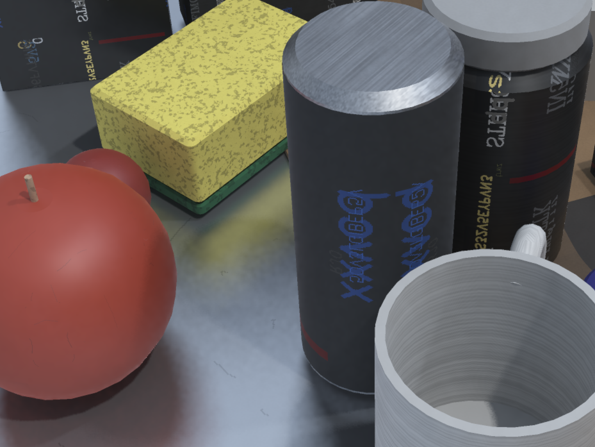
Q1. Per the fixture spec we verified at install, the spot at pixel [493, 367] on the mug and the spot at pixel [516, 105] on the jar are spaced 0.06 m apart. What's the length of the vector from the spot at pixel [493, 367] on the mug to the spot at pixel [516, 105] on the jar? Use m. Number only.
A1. 0.06

